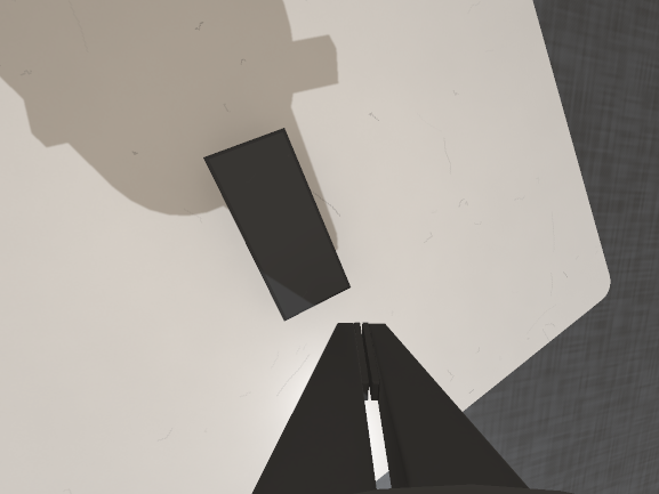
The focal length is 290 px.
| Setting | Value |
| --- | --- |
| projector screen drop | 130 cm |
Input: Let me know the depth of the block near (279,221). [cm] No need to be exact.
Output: 10
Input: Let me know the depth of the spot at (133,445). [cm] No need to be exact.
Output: 12
